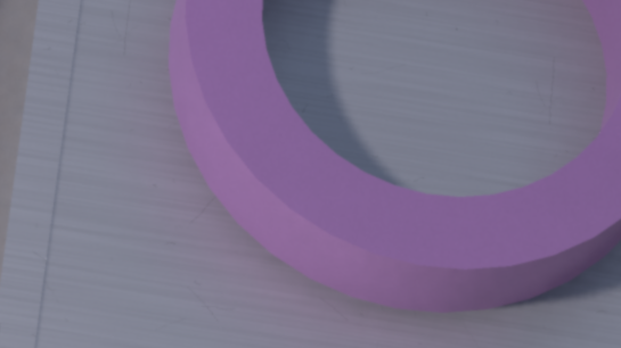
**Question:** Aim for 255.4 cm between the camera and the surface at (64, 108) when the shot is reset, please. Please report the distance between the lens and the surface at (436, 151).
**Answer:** 117.2 cm

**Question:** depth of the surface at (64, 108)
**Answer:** 116.1 cm

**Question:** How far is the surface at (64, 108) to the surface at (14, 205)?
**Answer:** 2.4 cm

